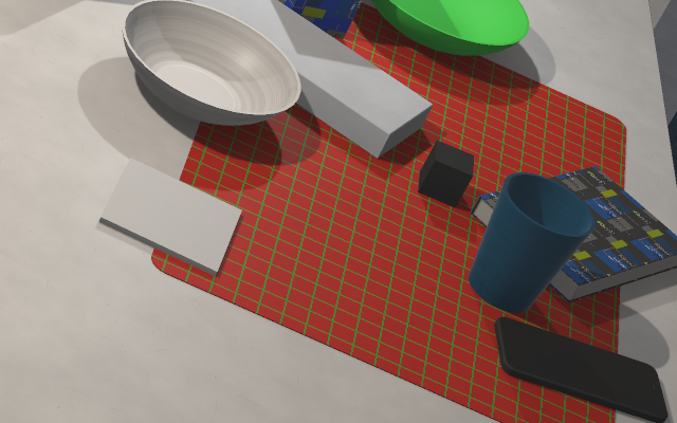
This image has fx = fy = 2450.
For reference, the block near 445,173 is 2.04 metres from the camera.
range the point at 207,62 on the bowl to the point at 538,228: 0.34 metres
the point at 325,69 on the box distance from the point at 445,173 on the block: 0.15 metres
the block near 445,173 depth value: 2.04 metres
